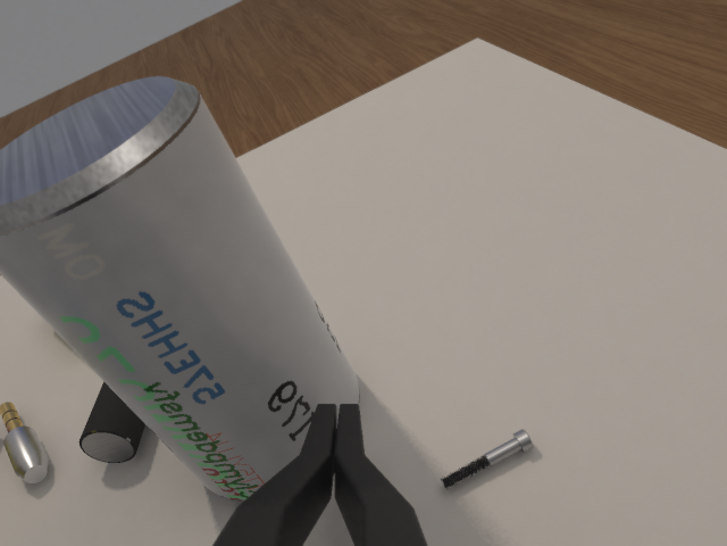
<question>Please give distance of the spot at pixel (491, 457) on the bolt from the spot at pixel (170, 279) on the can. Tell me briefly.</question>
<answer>About 4.1 inches.</answer>
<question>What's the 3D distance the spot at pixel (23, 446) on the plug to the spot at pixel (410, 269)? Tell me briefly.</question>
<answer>About 6.9 inches.</answer>
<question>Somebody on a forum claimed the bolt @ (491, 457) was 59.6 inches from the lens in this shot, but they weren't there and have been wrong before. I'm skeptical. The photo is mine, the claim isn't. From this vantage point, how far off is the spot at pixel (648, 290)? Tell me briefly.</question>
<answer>That's 8.2 inches.</answer>
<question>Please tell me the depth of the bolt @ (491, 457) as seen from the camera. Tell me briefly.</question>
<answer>Maybe 6.9 inches.</answer>
